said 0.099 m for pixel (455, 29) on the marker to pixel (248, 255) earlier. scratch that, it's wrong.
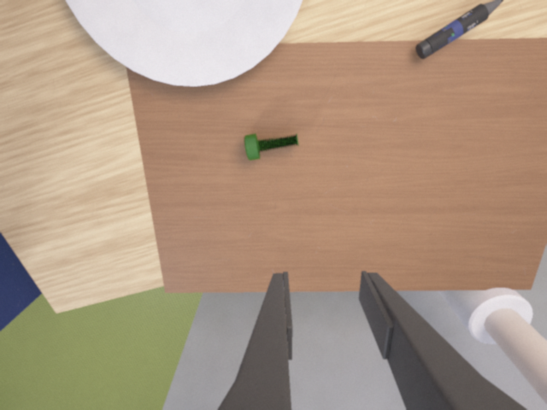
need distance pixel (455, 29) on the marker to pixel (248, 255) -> 0.357 m.
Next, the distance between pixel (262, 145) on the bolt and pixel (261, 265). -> 0.176 m.
